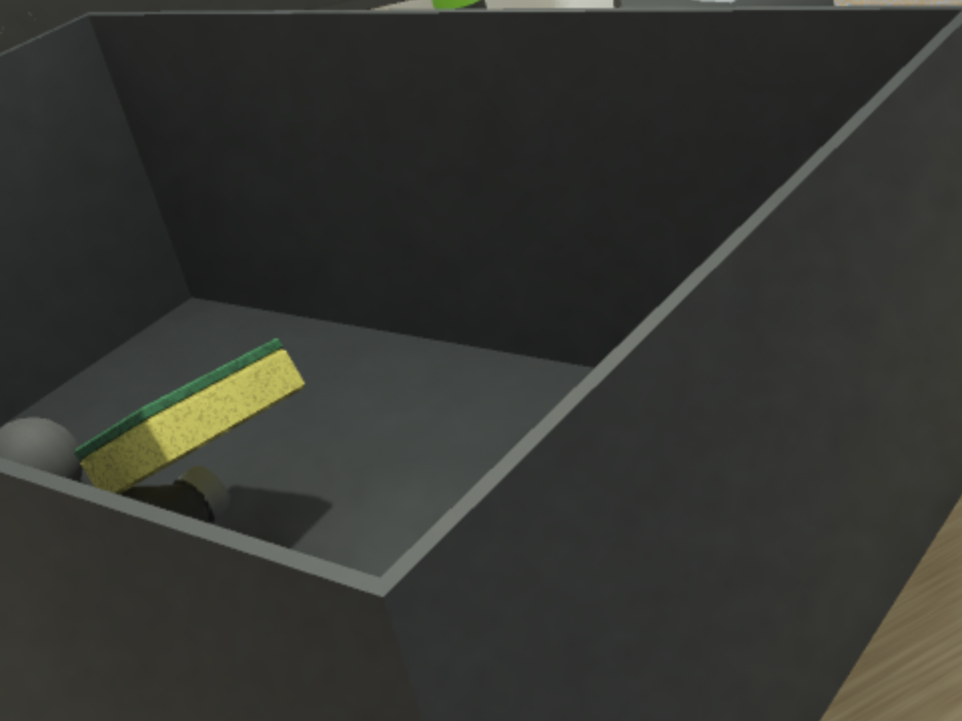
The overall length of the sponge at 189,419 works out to 11.4 centimetres.
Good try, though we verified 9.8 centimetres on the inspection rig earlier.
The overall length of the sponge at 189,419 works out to 9.8 centimetres.
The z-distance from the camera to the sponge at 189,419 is 57.1 centimetres.
